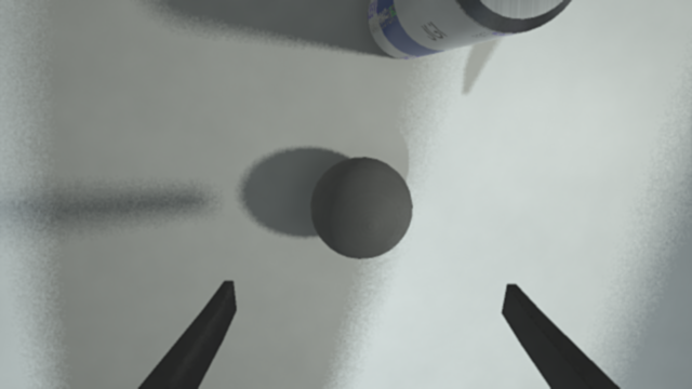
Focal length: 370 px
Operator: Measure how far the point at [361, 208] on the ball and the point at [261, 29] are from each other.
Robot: Straight line: 132 mm.
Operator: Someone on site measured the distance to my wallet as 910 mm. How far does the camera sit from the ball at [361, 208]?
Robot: Roughly 209 mm.
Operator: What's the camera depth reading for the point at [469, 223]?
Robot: The camera is 294 mm from the point at [469, 223].
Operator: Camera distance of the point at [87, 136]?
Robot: 239 mm from the camera.
